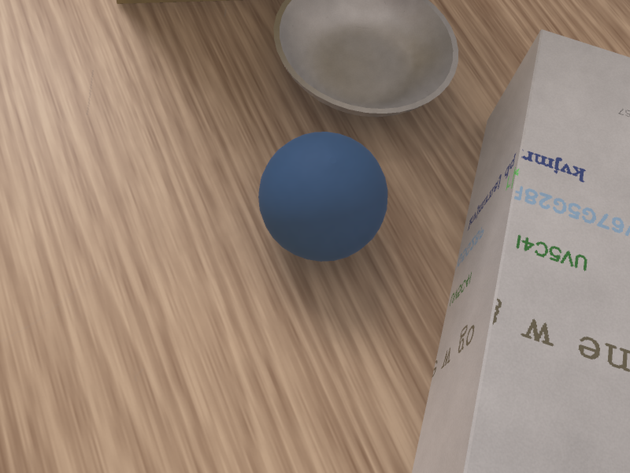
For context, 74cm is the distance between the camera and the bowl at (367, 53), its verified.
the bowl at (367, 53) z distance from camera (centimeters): 74
